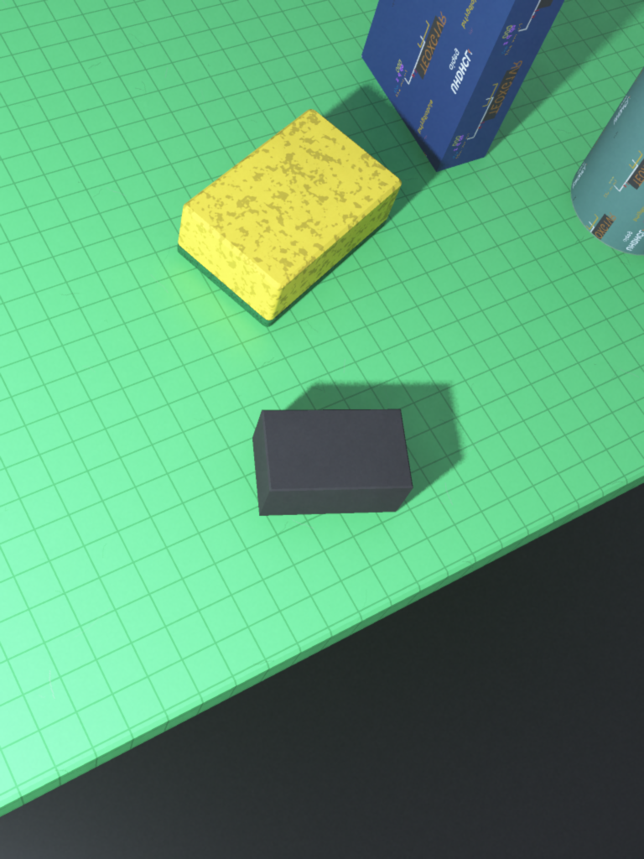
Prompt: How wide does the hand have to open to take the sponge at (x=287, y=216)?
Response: I'd estimate 76 millimetres.

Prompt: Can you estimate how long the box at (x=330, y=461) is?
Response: My estimate is 74 millimetres.

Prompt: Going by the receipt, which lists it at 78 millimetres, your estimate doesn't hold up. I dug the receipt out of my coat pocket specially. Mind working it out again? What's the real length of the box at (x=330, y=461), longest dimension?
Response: 78 millimetres end to end.

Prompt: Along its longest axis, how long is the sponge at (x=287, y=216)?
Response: It's 116 millimetres long.

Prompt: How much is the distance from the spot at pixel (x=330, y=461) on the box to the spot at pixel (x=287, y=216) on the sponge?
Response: I get 144 millimetres.

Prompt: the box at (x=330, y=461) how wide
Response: 53 millimetres wide.

